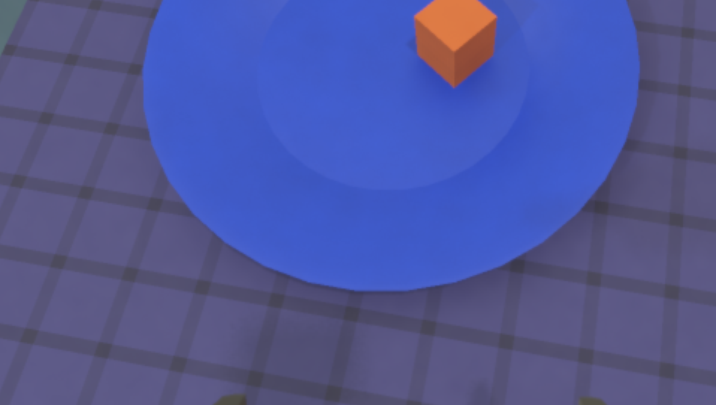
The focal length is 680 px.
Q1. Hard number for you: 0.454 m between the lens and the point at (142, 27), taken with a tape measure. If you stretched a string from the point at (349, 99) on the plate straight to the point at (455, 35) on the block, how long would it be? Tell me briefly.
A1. 0.077 m

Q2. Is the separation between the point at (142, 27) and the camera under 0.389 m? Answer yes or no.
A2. no

